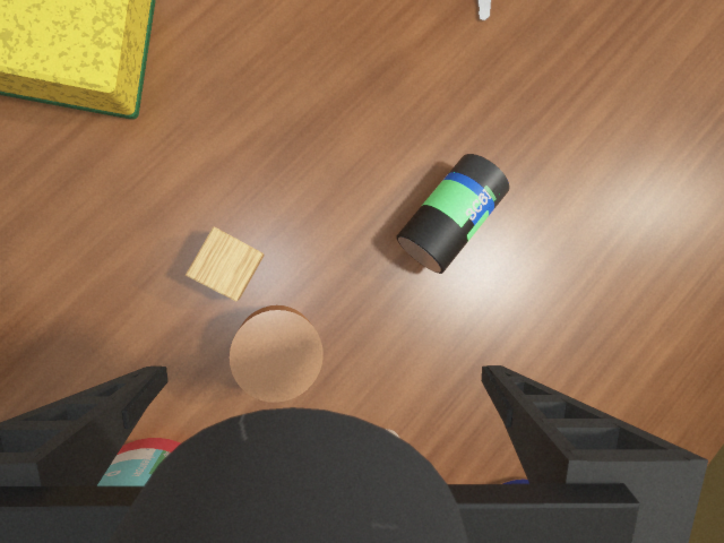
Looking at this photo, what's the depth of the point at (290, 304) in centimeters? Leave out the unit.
24.9
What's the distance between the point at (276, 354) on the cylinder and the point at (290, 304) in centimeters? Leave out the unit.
4.1
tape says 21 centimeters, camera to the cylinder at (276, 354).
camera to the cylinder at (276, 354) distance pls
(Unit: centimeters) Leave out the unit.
21
